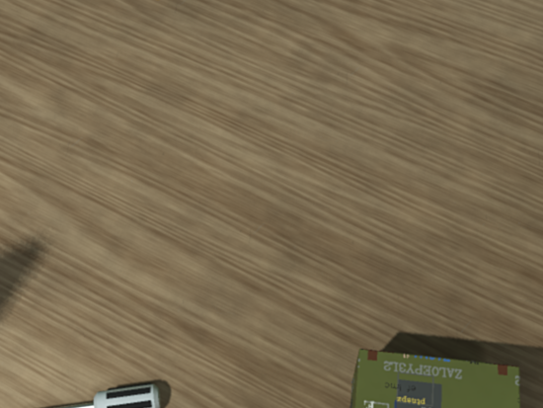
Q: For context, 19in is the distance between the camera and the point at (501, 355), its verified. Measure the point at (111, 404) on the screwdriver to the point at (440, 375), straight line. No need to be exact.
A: 7in
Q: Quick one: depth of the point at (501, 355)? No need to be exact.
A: 19in
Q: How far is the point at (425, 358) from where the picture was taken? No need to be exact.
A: 17in
